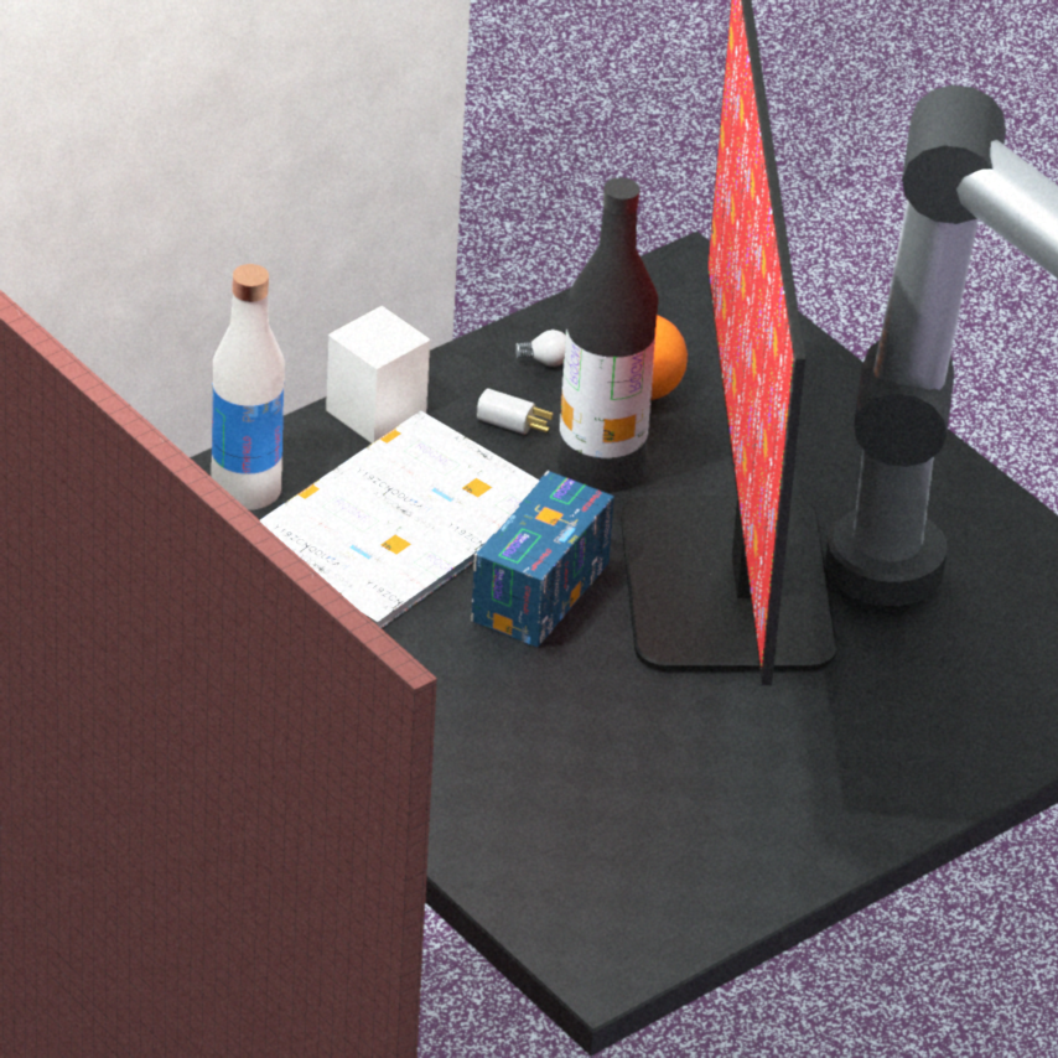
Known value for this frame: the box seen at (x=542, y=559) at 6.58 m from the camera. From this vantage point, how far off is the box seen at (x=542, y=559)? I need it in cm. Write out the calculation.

Distance from the camera ≈ 658.0 cm (your figure)
Answer: 658.0 cm
